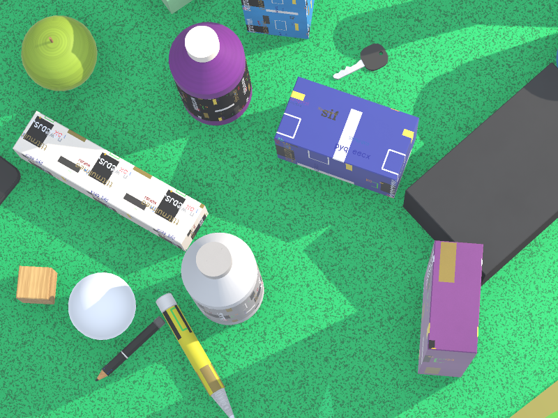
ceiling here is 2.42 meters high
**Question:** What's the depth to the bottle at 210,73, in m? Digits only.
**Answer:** 1.28

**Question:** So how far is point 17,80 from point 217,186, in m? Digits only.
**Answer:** 0.23

